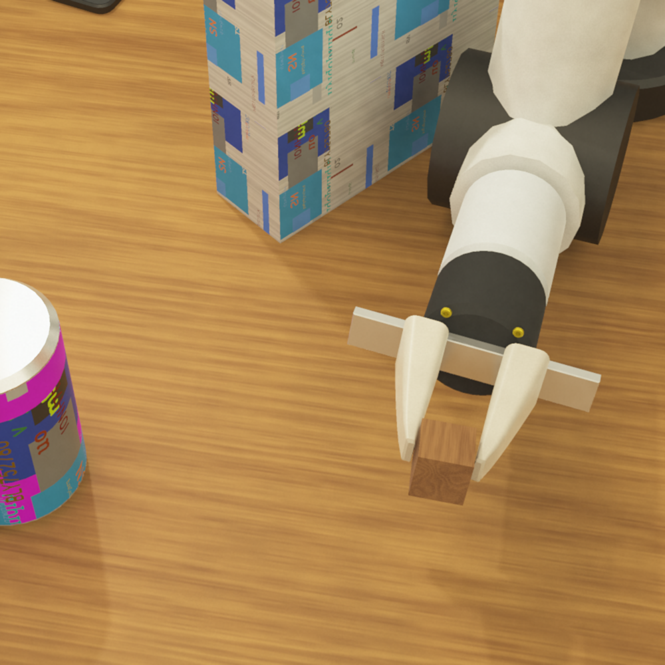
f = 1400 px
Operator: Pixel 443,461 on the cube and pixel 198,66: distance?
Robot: Roughly 44.9 centimetres in a straight line.
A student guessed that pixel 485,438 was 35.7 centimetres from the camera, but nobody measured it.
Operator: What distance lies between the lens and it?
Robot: 60 centimetres or so.
